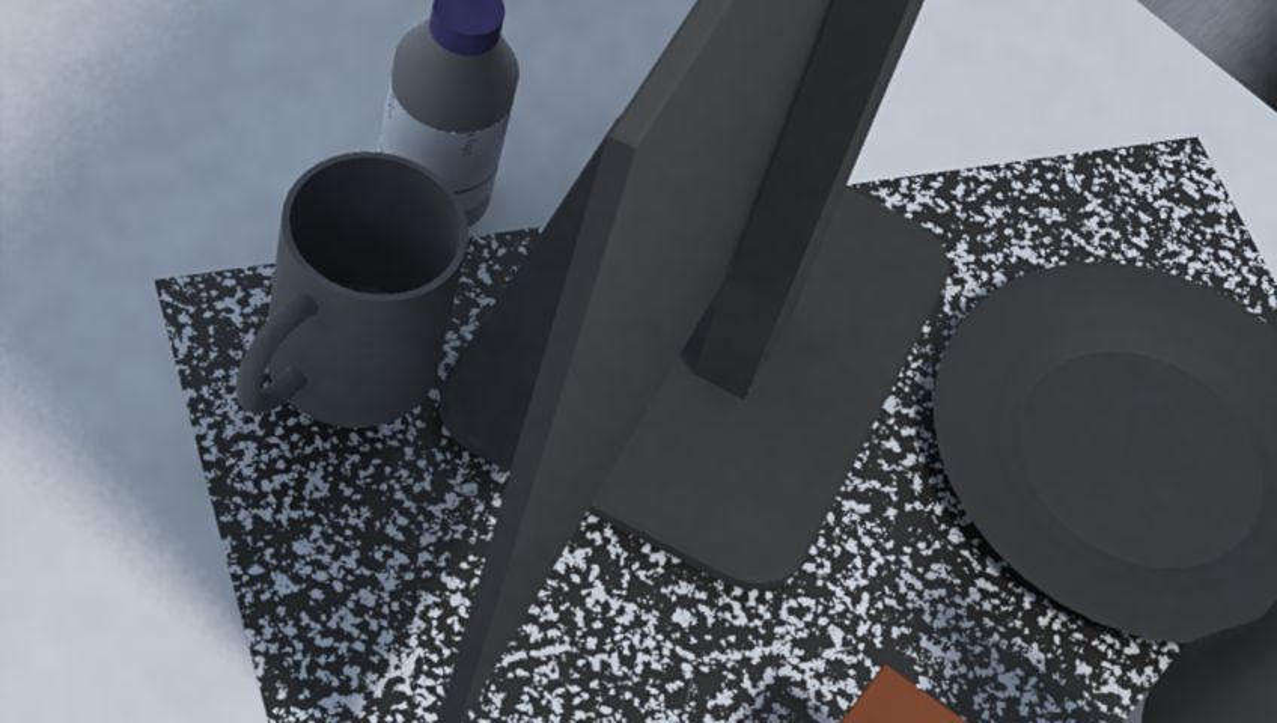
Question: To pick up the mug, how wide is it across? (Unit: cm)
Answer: 7.2 centimeters

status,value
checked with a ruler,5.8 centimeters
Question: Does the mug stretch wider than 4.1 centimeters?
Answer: yes

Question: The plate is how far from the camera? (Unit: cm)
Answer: 90.1 centimeters

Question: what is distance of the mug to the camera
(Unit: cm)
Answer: 80.2 centimeters

